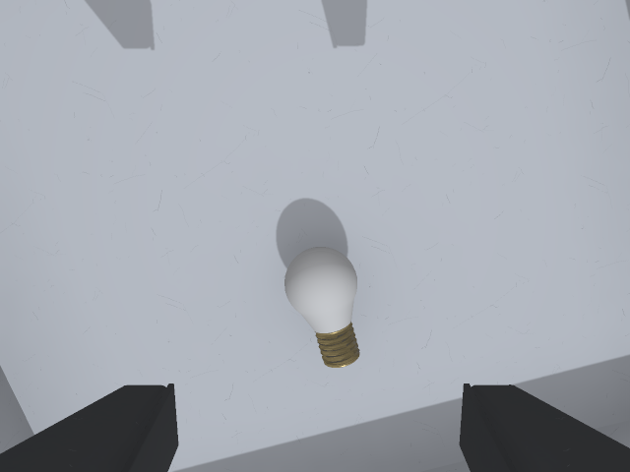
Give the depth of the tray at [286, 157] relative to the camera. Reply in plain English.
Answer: Around 15.9 cm.
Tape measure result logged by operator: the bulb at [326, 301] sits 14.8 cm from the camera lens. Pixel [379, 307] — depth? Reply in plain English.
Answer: The depth is 17.2 cm.
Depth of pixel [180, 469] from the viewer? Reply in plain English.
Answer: Depth: 18.7 cm.
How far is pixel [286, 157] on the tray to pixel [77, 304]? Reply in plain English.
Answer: I get 8.3 cm.
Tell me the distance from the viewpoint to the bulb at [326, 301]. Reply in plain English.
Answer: It's 14.8 cm, as stated.
